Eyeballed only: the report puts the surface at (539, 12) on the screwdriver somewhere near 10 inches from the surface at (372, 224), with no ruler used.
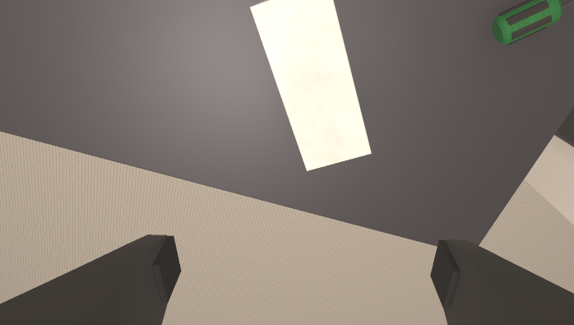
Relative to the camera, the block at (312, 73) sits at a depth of 10 inches.
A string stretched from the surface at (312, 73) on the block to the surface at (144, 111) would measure 7 inches.
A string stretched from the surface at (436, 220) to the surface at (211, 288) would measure 54 inches.
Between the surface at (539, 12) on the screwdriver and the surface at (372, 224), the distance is 9 inches.
